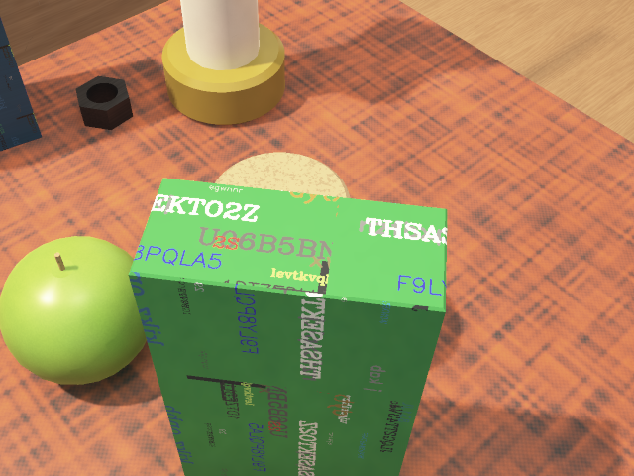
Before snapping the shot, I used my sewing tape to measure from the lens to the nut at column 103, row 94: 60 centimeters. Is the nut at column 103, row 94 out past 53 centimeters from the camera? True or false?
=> true
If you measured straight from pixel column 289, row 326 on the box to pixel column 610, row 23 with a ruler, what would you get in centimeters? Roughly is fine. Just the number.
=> 226
